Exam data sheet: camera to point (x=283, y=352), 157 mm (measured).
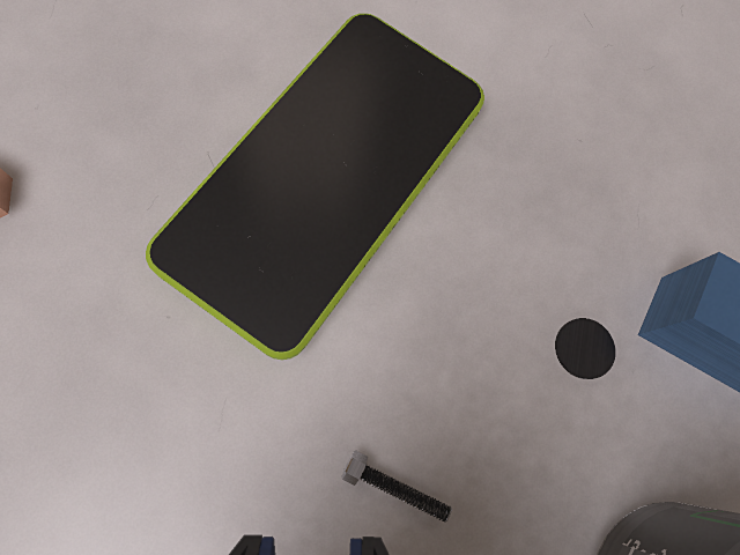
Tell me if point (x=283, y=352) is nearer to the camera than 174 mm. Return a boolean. True
